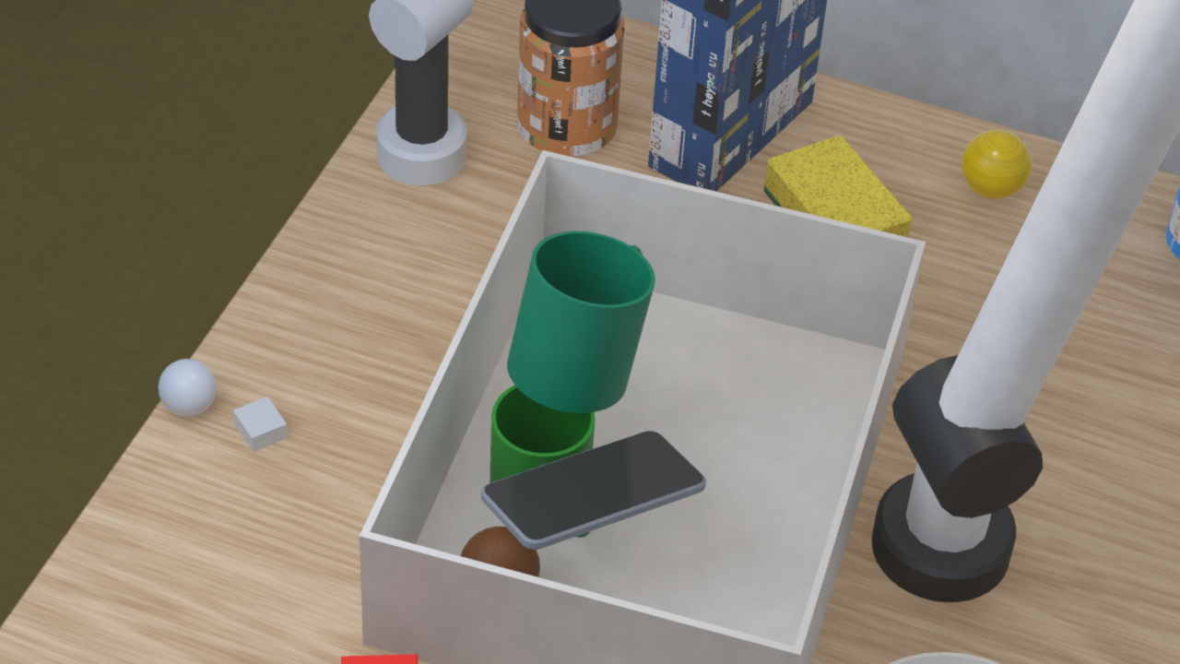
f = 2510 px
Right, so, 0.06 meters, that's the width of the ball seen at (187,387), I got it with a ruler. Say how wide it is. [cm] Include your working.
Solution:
Physical span = 6.0 cm (as stated)
So the width is 6.0 cm.
